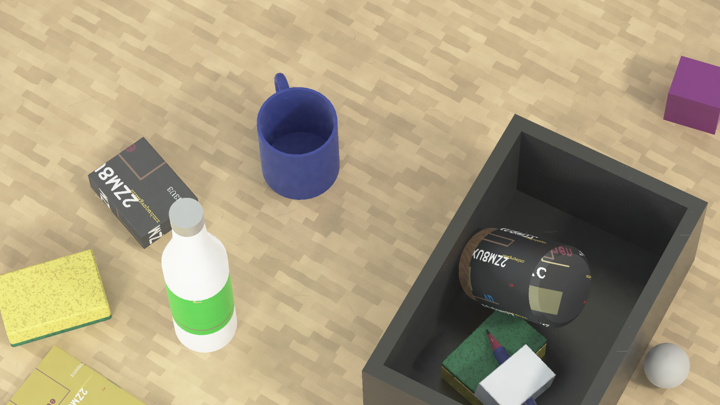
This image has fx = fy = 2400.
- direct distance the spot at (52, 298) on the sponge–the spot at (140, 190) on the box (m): 0.14
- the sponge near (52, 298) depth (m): 2.28
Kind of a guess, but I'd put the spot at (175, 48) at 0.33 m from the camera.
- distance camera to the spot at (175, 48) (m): 2.44
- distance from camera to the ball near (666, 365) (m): 2.22
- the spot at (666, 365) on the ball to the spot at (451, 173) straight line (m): 0.3
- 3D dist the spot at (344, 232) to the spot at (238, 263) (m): 0.11
